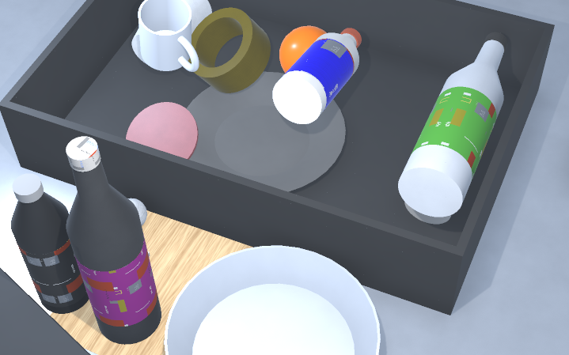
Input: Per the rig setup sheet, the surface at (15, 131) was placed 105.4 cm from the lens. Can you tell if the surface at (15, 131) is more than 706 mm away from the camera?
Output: yes
